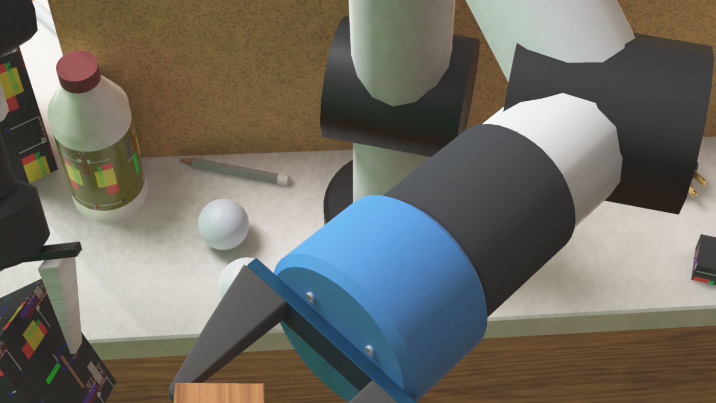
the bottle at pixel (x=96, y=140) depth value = 908 mm
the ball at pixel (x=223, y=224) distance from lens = 943 mm
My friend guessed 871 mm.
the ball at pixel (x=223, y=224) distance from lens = 943 mm
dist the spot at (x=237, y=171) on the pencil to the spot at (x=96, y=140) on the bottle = 139 mm
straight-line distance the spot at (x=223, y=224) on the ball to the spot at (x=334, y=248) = 448 mm
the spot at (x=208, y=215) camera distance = 947 mm
